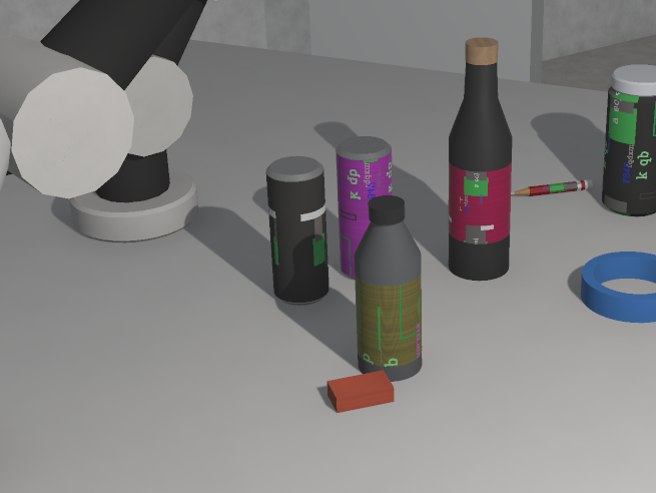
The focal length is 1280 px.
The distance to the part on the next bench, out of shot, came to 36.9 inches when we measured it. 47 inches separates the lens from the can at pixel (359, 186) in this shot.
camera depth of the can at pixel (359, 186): 47 inches
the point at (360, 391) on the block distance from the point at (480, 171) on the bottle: 10.3 inches
